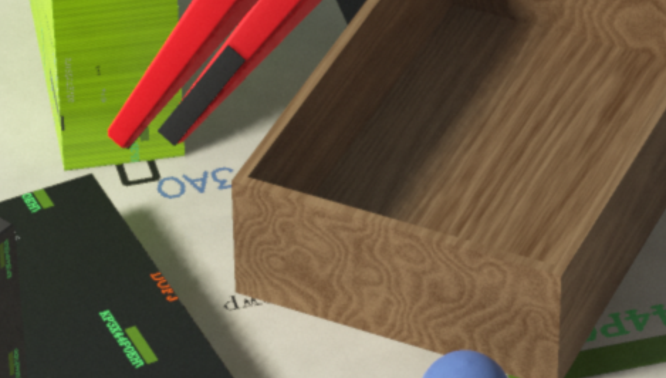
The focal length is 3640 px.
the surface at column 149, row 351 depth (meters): 1.5
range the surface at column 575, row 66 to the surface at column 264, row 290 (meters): 0.2
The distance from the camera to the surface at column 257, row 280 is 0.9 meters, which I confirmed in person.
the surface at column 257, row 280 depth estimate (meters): 0.9
